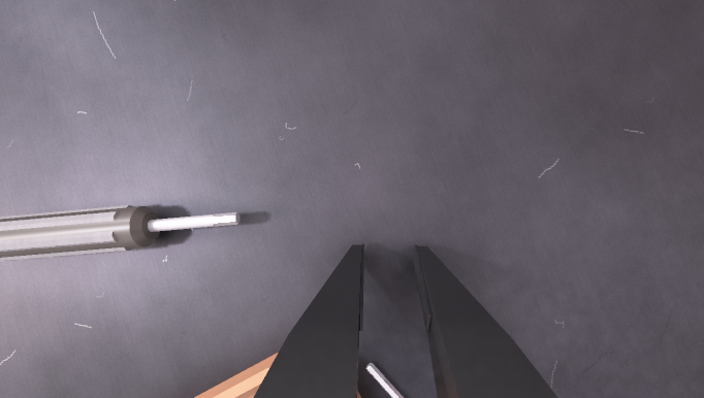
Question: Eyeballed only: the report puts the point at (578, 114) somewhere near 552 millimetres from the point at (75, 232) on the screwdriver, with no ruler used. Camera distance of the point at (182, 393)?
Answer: Approximately 149 millimetres

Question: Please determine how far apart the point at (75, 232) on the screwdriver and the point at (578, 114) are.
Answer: Approximately 221 millimetres

